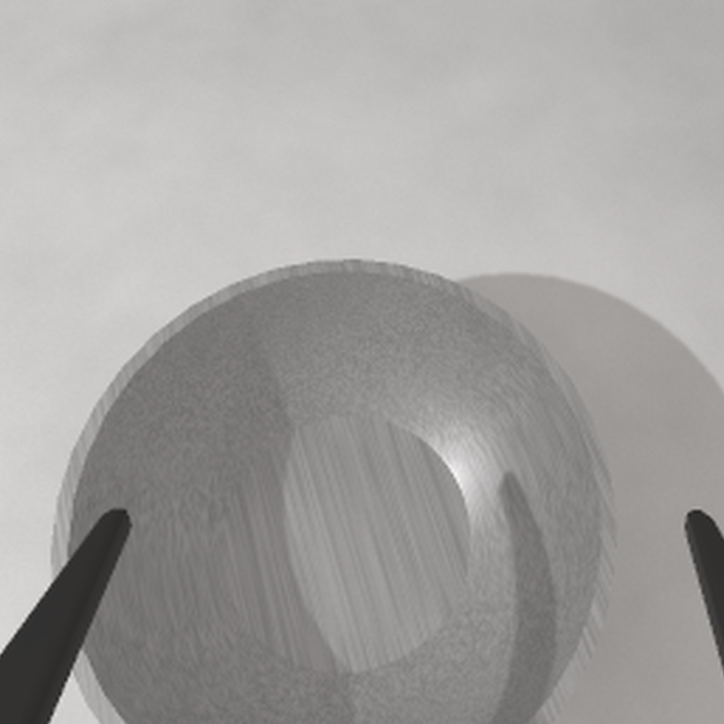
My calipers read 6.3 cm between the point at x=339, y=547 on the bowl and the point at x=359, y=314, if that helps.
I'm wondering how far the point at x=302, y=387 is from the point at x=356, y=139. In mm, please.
It comes to 98 mm.

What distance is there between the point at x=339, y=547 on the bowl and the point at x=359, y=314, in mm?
From what you told me, 63 mm.

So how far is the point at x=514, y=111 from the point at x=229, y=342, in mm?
It comes to 140 mm.

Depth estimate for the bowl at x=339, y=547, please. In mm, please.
229 mm.

